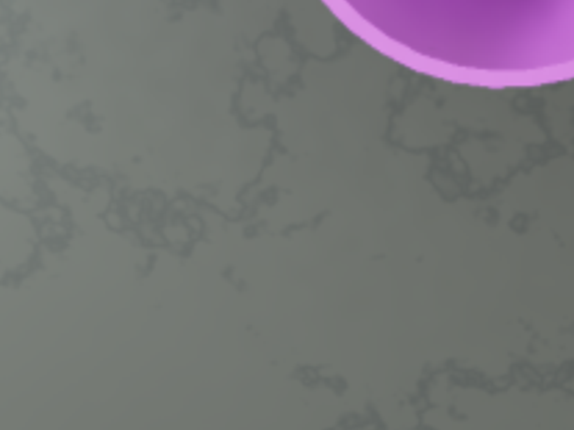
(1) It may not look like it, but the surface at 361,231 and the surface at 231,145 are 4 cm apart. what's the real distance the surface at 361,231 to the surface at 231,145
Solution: 4 cm.
